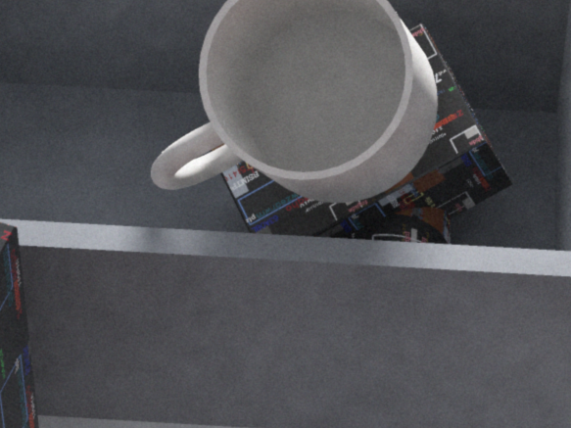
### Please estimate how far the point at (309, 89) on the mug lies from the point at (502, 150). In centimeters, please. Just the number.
14.1

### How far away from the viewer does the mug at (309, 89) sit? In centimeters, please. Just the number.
126.1

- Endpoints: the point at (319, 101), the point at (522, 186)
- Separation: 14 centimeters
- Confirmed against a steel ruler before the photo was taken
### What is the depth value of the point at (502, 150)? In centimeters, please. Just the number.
139.8

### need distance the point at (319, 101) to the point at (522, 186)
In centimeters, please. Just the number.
14

